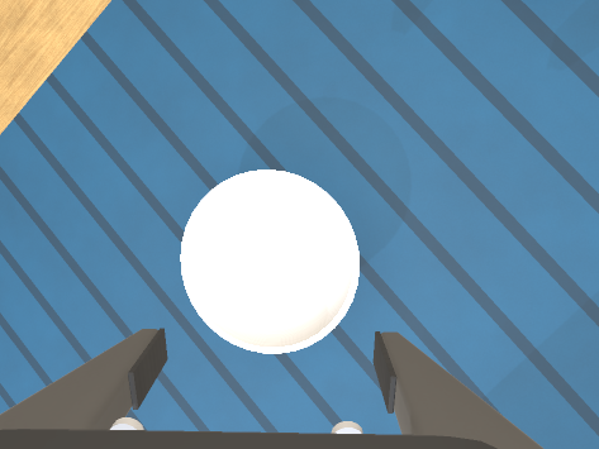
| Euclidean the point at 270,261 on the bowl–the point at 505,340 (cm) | 12.4 |
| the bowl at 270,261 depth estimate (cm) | 18.9 |
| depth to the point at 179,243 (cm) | 20.3 |
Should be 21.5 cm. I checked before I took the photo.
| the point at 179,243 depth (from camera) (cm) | 21.5 |
